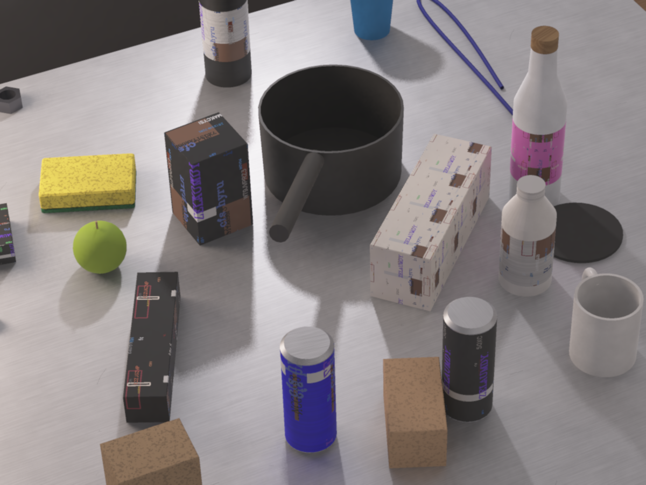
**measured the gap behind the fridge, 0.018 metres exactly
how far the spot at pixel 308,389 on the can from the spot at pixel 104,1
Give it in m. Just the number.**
0.92

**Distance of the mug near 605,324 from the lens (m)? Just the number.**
1.84

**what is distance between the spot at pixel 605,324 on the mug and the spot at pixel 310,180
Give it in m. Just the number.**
0.37

